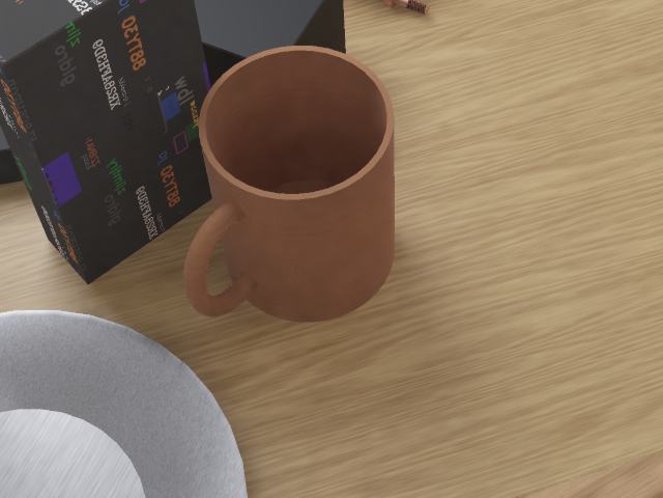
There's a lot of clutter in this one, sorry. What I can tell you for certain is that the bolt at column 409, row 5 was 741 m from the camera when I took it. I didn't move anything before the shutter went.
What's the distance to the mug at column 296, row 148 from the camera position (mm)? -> About 658 millimeters
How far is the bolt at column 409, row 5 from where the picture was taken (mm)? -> 741 m can't be right. It looks like about 741 millimeters.
